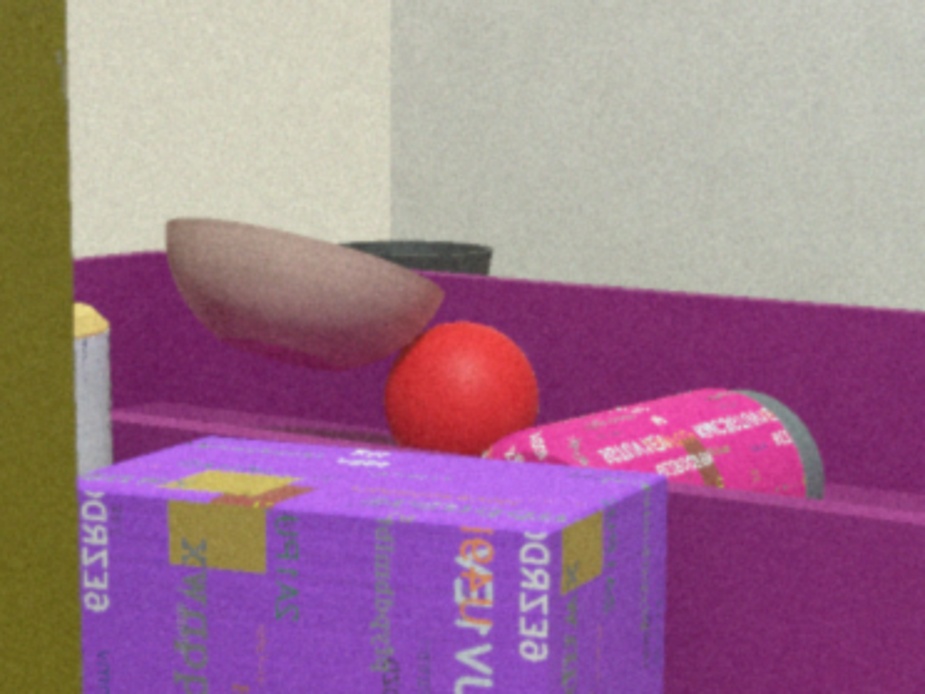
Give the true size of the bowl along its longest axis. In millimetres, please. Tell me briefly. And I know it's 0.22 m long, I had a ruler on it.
220 mm.
